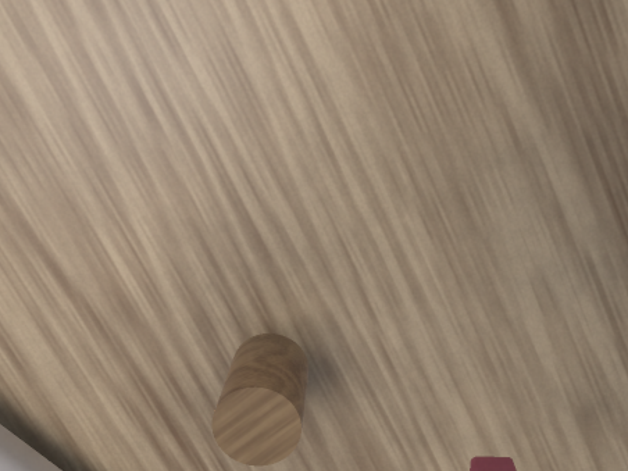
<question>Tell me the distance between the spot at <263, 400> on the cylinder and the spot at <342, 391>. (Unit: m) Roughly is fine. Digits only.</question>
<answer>0.04</answer>
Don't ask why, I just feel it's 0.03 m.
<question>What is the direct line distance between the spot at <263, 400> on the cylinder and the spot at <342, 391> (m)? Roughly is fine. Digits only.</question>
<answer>0.04</answer>
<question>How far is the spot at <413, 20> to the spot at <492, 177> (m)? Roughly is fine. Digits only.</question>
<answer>0.04</answer>
